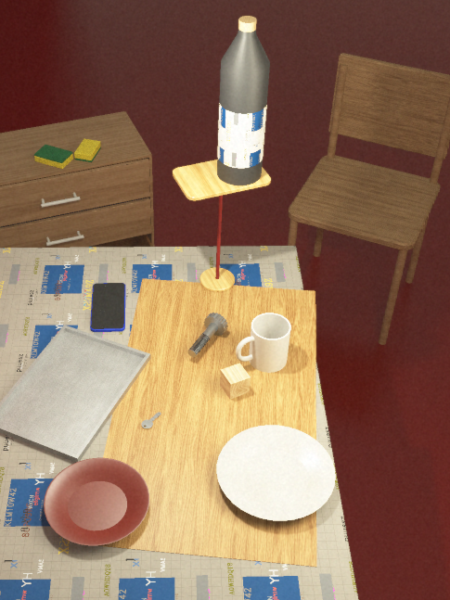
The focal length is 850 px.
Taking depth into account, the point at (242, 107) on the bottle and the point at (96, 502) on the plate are 0.75 m apart.
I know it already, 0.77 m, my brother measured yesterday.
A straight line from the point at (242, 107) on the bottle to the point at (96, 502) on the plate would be 0.77 m long.
